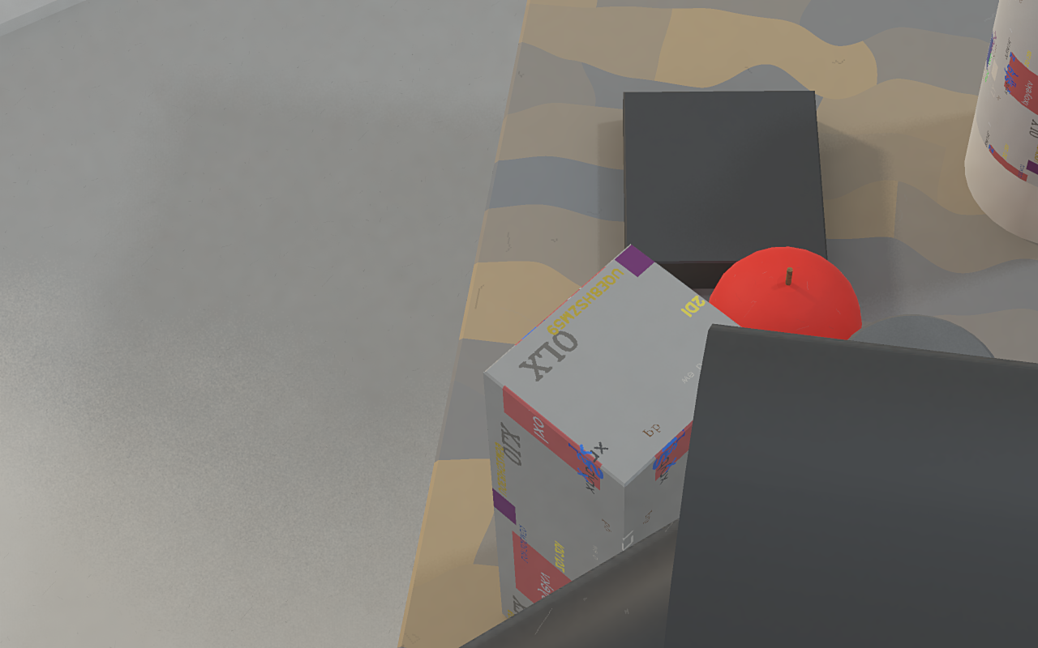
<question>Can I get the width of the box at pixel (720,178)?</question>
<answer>Looks like 92 mm.</answer>
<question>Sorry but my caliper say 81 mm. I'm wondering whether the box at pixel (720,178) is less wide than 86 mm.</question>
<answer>yes</answer>
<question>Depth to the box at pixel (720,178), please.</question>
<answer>The camera is 930 mm from the box at pixel (720,178).</answer>
